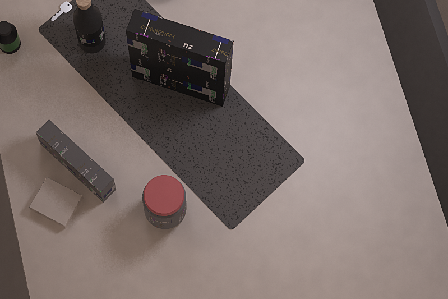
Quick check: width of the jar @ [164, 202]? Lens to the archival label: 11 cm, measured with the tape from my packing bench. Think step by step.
Distance ≈ 248.6 cm
Endpoints: (143, 202), (185, 201)
Apparent span = √((185 - 143)² + (202 - 201)²) = 42 px
Focal length ≈ 1240 px
True span = distance · apparent span / focal length = 248.6 · 42 / 1240 = 8.4 cm
